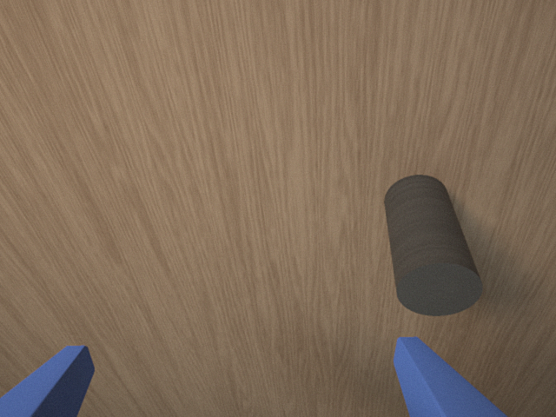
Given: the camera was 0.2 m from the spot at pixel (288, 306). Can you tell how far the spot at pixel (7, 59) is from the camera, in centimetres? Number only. 13.5
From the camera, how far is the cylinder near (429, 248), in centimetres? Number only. 10.9
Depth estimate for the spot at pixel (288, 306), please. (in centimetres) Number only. 20
